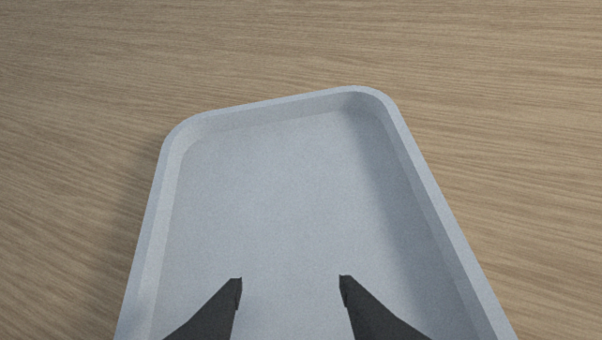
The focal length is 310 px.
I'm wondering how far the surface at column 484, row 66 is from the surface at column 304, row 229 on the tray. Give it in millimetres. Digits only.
224
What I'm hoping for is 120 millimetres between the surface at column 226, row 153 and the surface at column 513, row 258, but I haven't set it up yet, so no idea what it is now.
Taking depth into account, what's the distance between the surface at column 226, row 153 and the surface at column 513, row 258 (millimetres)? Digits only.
200
